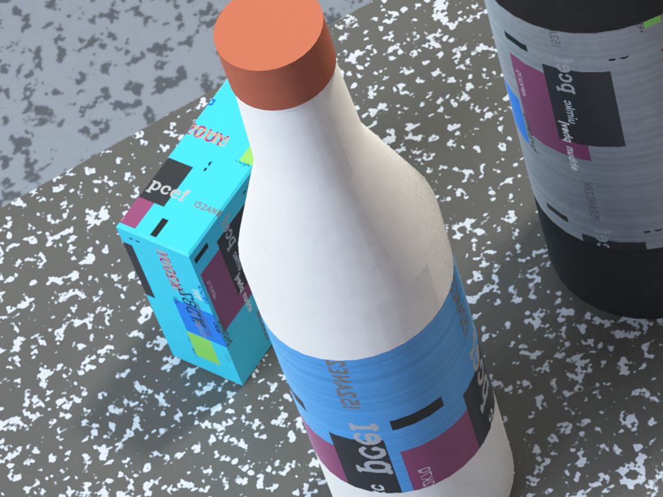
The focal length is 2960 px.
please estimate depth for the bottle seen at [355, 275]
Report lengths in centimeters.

83.5

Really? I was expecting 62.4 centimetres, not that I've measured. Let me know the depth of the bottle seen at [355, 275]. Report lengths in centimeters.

83.5

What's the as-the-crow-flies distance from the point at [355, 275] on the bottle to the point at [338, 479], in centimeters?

11.4

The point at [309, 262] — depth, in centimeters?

83.3

